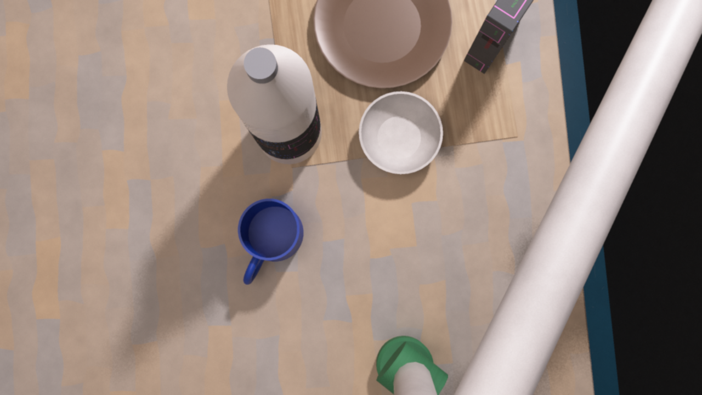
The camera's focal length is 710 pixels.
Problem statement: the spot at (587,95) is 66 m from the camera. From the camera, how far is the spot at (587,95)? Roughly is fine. I think there's been a mix-up: it looks like 66 inches, not 66 m.
